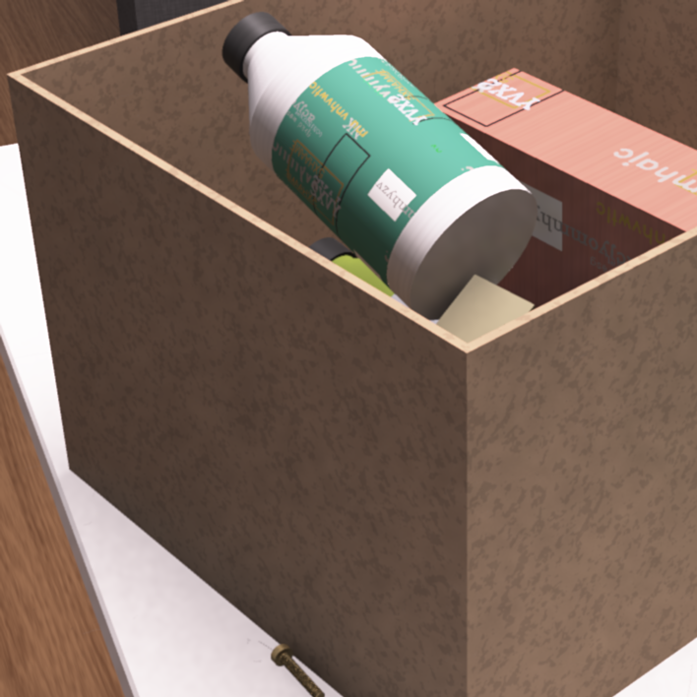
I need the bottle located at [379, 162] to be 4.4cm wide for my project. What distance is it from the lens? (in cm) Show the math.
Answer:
True size ≈ 6.8 cm
Endpoints: (311, 209), (425, 95)
Apparent size = √((425 − 311)² + (209 − 95)²) = 161 px
Focal length ≈ 1780 px
Distance from the camera = focal length × true size / apparent size = 1780 × 6.8 / 161 = 75.2 cm
